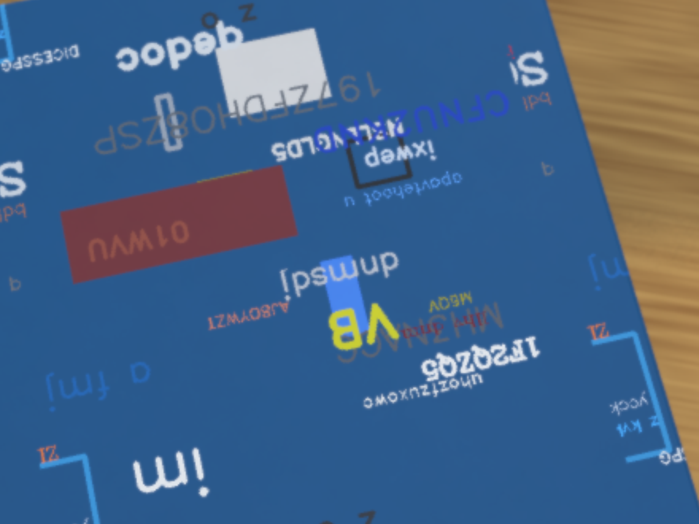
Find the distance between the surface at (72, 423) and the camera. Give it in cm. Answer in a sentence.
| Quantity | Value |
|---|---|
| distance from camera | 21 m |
About 21.4 cm, going by the photo. Is 21 m a typo?
